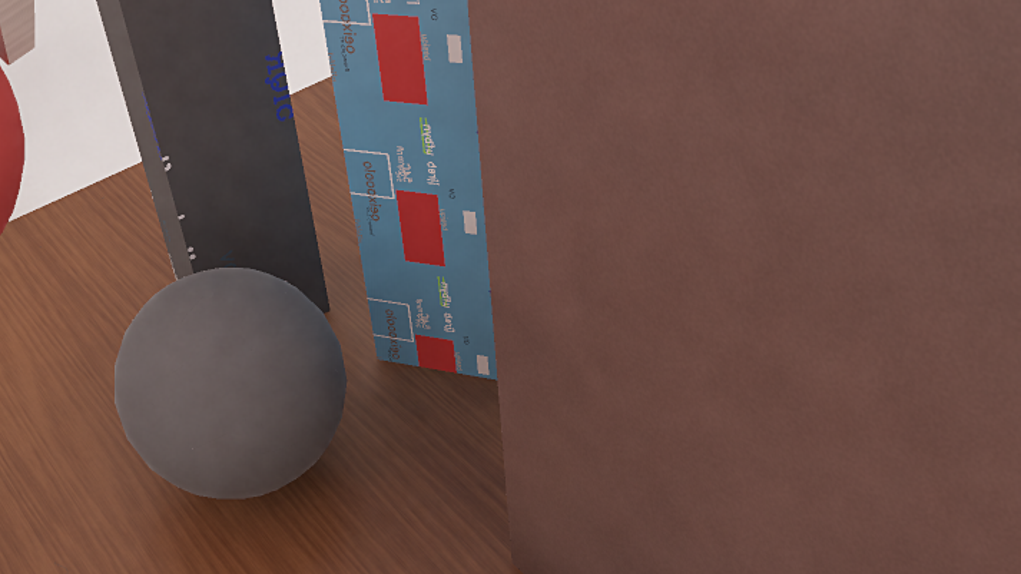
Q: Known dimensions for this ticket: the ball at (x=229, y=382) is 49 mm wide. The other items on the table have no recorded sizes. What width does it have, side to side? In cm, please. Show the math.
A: Actual span ≈ 4.9 cm (from the question)
There's nothing to calculate: the width is 4.9 cm.
